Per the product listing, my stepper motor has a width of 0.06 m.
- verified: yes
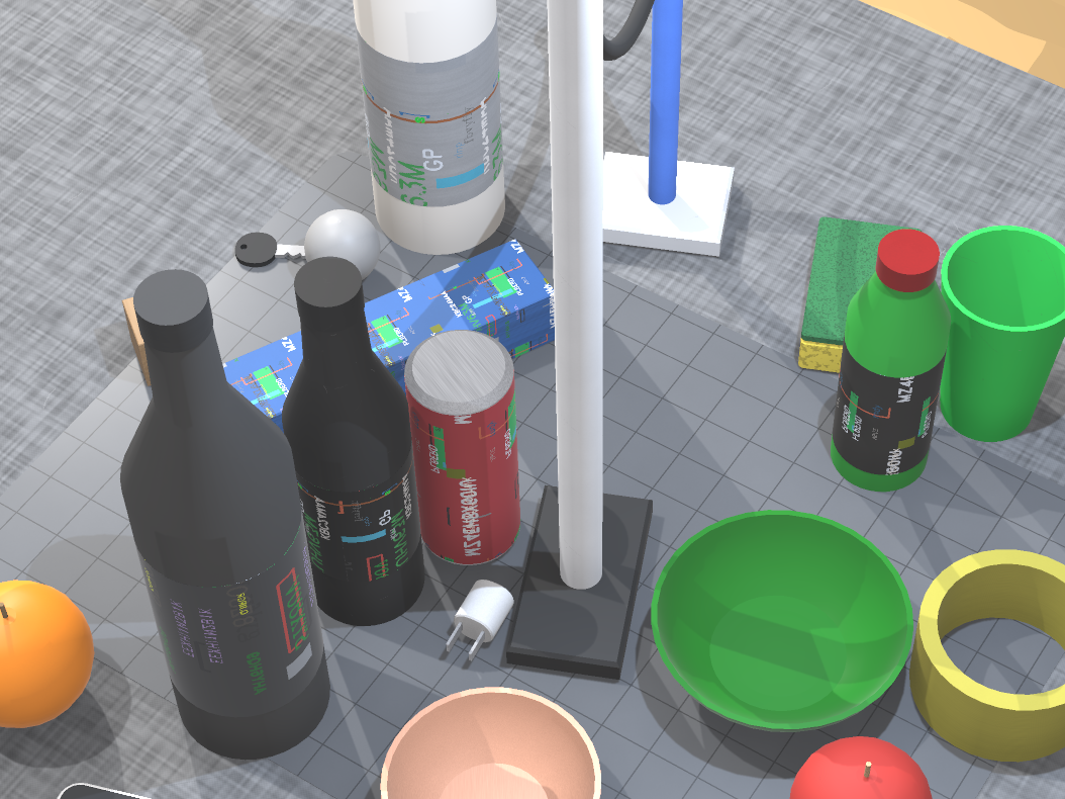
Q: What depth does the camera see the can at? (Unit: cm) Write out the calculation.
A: Physical span ~ 5.1 cm
Endpoints: (413, 450), (516, 444)
Apparent span = sqrt((516 - 413)**2 + (450 - 444)**2) = 103 px
Focal length ~ 2430 px
Distance from the camera = focal length * physical span / apparent span = 2430 * 5.1 / 103 = 120.3 cm
